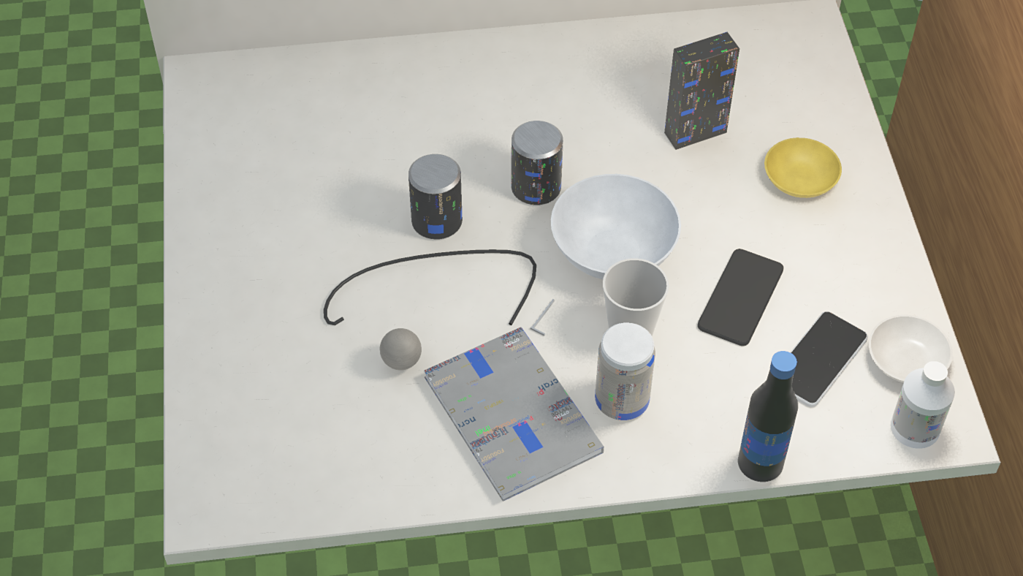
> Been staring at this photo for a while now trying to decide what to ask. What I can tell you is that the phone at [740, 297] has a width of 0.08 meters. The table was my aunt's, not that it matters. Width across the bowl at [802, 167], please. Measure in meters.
0.12 meters
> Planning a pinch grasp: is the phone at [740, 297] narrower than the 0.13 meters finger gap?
yes
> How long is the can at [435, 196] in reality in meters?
0.13 meters end to end.
